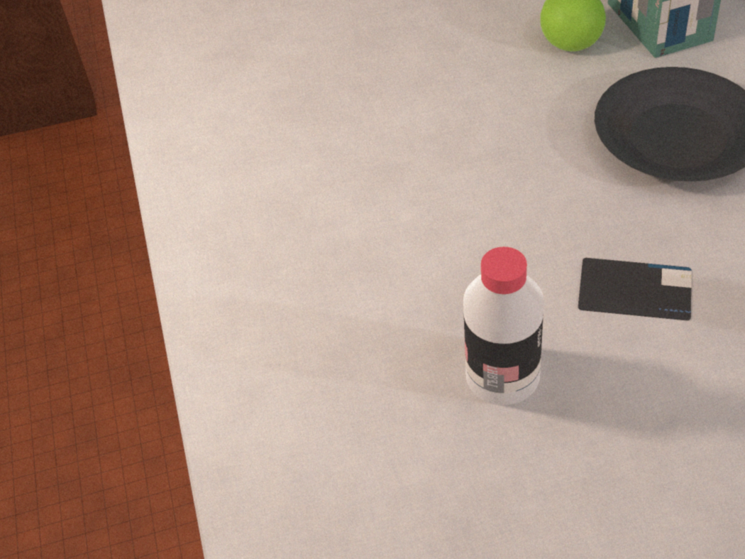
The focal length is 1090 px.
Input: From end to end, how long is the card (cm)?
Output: 8.5
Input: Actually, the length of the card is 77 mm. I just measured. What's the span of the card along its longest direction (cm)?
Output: 7.7
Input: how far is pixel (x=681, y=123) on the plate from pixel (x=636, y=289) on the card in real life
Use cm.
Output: 17.8
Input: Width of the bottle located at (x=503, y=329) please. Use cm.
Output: 4.7
